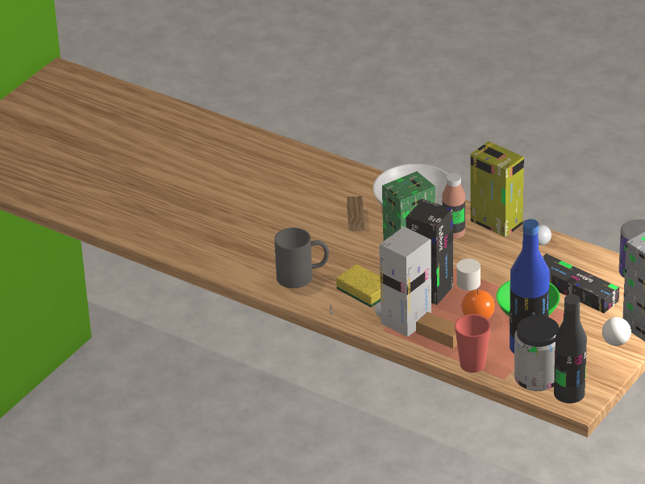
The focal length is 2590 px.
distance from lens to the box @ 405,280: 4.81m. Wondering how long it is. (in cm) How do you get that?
Distance from the camera ≈ 481.0 cm, as given
Edges: (404, 227), (407, 336)
Size in the image = √((407 − 404)² + (336 − 227)²) = 109 px
True size = distance from the camera × size in the image ÷ focal length = 481.0 × 109 ÷ 2590 = 20.2 cm
